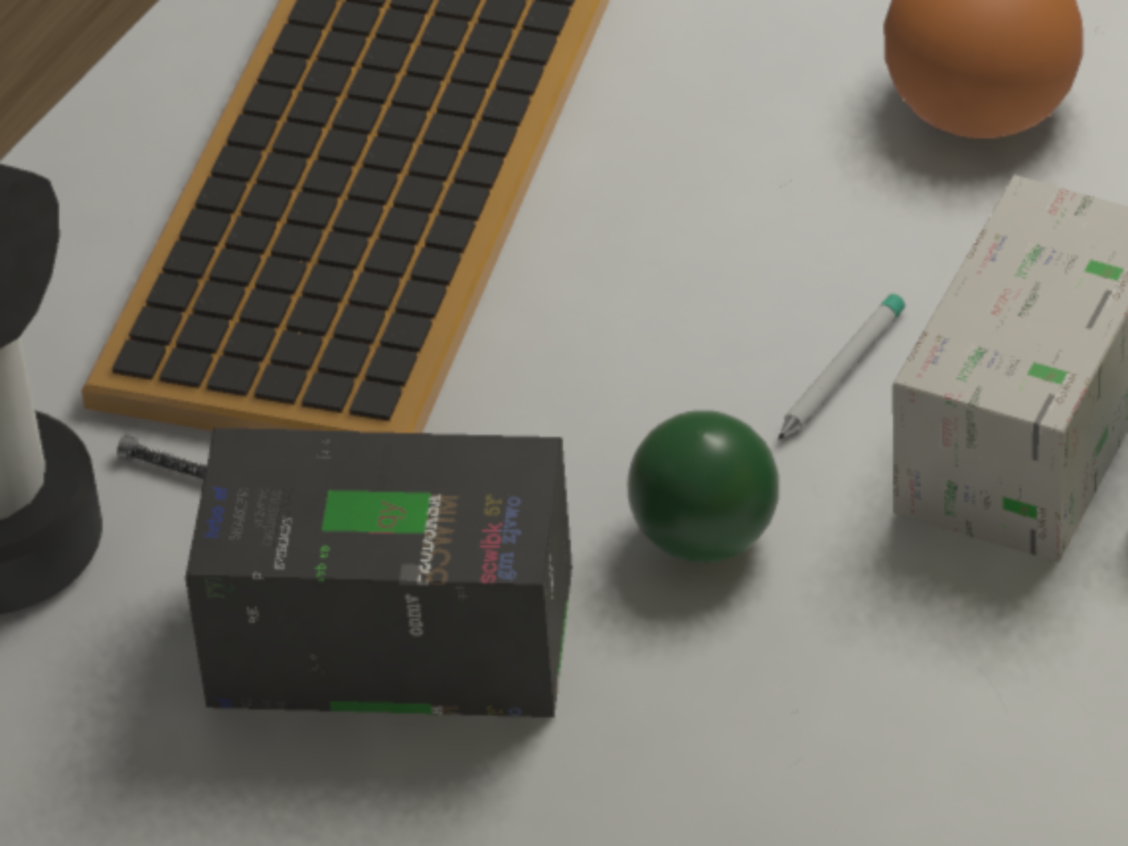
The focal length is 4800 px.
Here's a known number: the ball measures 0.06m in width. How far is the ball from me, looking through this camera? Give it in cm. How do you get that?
True size = 6.0 cm (as stated)
Edges: (649, 432), (756, 539)
Apparent size = √((756 − 649)² + (539 − 432)²) = 151 px
Depth = focal length × true size ÷ apparent size = 4800 × 6.0 ÷ 151 = 190.7 cm
